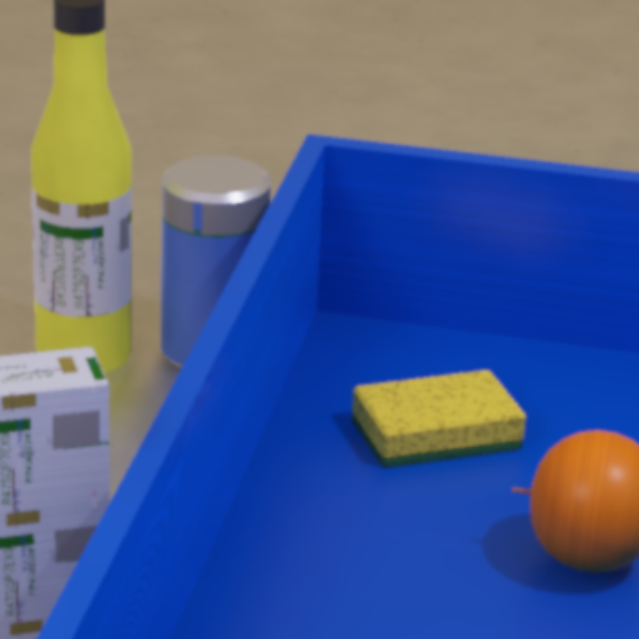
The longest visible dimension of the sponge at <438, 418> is 9.4 cm.
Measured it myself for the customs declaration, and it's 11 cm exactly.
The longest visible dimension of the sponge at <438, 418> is 11 cm.
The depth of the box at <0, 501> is 116.3 cm.
